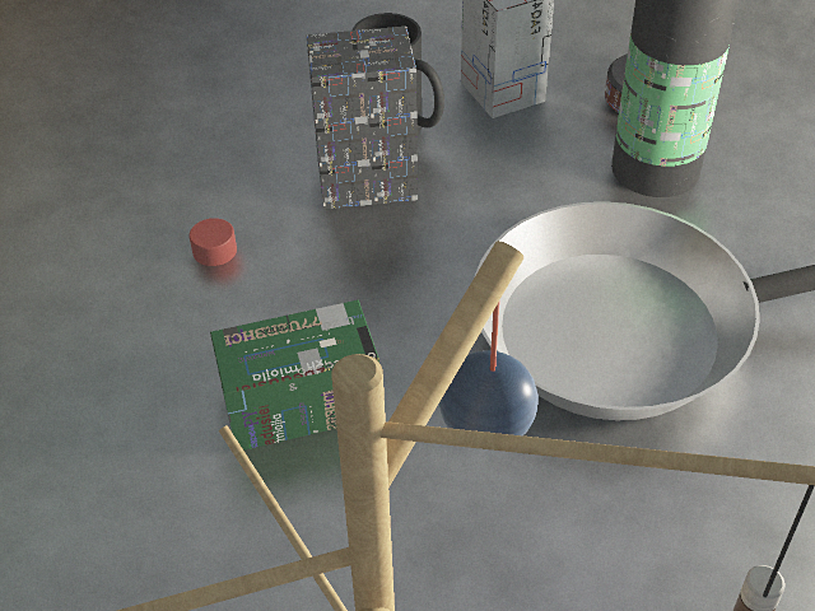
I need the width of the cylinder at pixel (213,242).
Looks like 40 mm.
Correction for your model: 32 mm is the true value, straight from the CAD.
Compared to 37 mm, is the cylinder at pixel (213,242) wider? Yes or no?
No.
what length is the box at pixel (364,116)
132 mm end to end.
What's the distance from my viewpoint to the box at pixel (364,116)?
That's 830 mm.
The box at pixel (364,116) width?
72 mm
